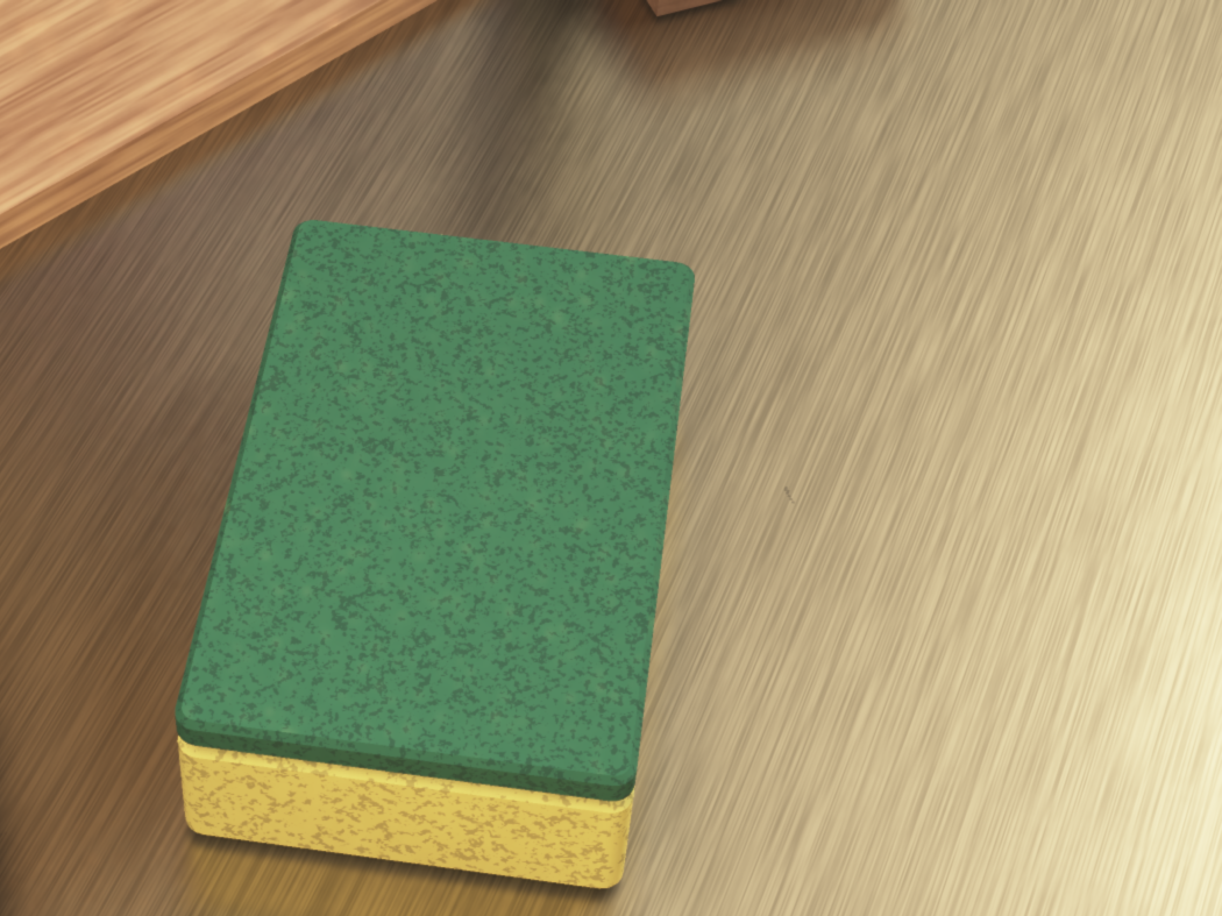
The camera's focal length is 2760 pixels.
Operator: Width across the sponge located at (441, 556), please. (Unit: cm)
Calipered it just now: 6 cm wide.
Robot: 6 cm.
